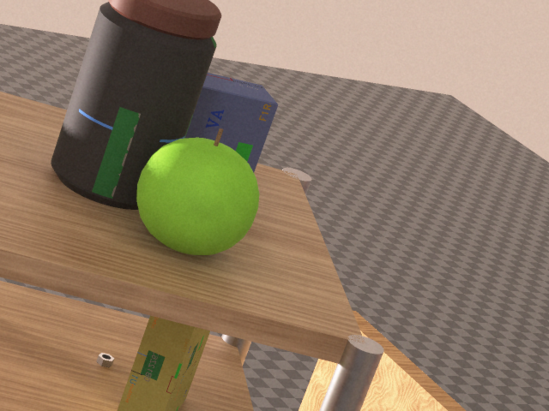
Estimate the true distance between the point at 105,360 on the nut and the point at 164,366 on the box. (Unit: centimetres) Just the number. 10
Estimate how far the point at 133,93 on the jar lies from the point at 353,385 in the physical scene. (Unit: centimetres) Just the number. 21
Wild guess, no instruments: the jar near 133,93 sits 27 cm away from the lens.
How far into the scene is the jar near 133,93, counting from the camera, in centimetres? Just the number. 104.1
